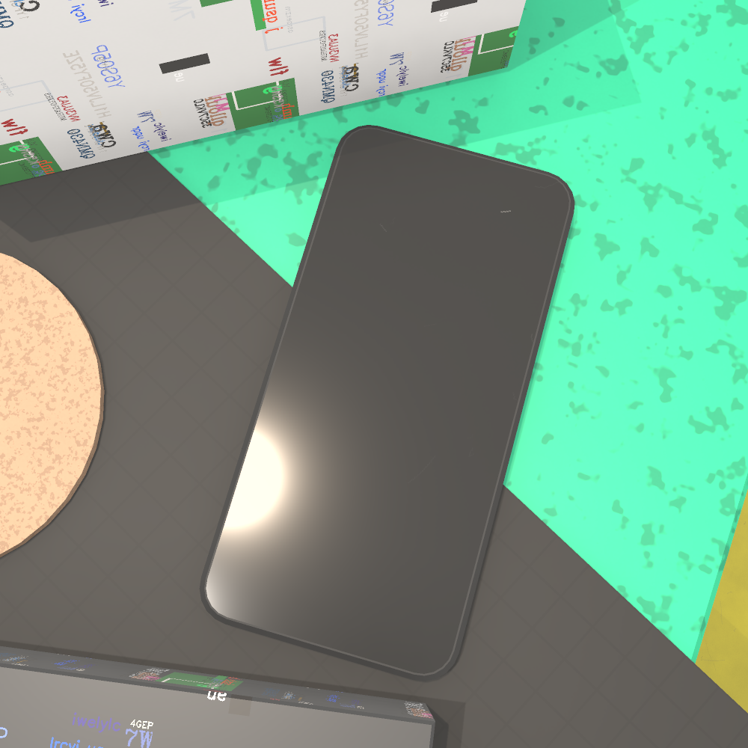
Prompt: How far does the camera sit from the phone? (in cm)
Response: The phone sits about 28.8 cm away.

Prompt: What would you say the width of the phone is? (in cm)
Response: Around 7.1 cm across.

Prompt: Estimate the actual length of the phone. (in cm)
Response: Estimated 14.8 cm.

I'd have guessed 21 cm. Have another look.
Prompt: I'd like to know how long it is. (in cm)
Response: It's 14.8 cm long.

